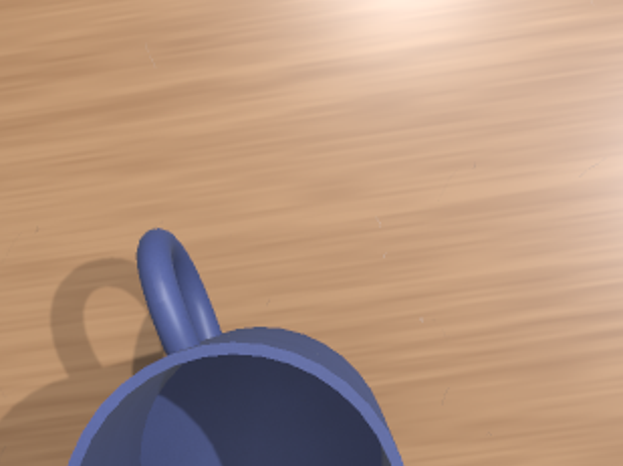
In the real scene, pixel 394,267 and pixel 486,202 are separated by 4 cm, point to point.
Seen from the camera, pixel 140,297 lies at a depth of 34 cm.
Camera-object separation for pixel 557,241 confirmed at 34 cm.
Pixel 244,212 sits 34 cm from the camera.
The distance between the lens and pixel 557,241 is 34 cm.
